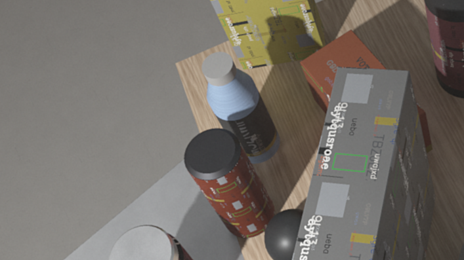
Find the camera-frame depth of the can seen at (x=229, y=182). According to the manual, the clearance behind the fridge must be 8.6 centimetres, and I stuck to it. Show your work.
Physical size ≈ 5.1 cm
Opposite edges: (207, 198), (253, 167)
Size in the image = √((253 − 207)² + (198 − 167)²) = 55 px
Focal length ≈ 910 px
Distance from the camera = focal length × physical size ÷ size in the image = 910 × 5.1 ÷ 55 = 84.4 cm
